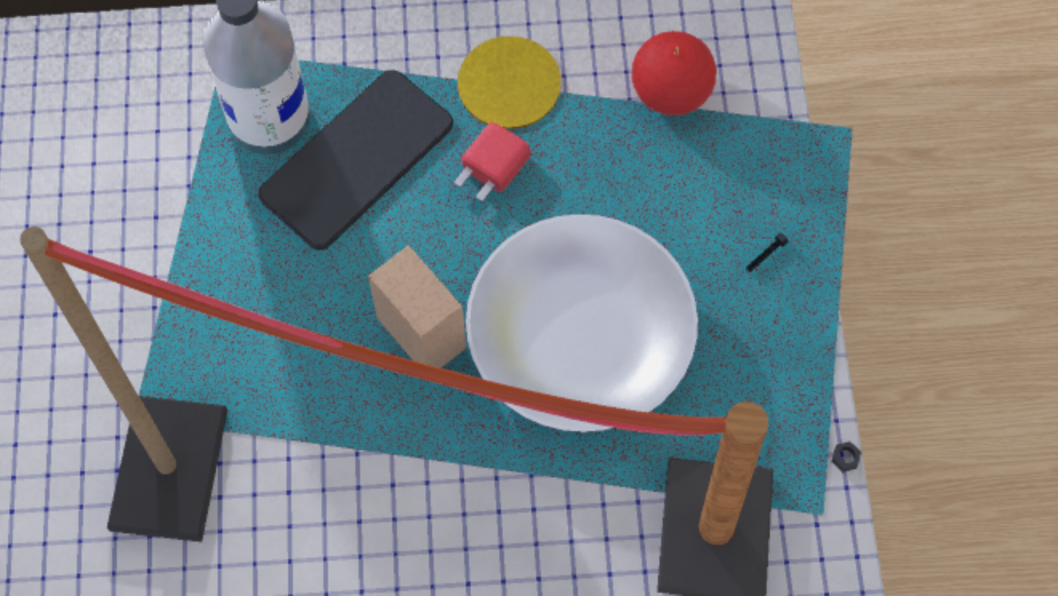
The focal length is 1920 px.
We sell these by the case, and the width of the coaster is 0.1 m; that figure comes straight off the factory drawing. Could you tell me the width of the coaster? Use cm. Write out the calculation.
True span = 10.0 cm (from the question)
There's nothing to calculate: the width is 10.0 cm.
